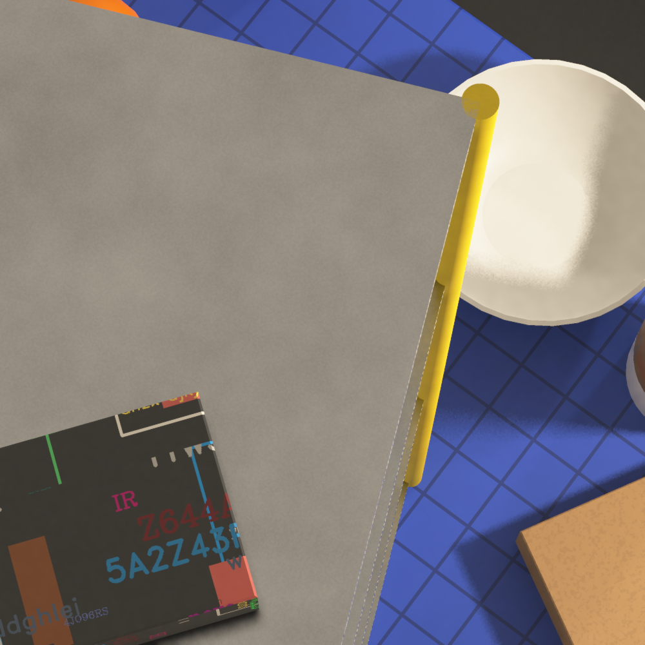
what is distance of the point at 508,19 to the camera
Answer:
95.4 in
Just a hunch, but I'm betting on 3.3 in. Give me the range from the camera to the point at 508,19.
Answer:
95.4 in
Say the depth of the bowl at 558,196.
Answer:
65.4 in
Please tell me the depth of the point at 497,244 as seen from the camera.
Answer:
65.1 in
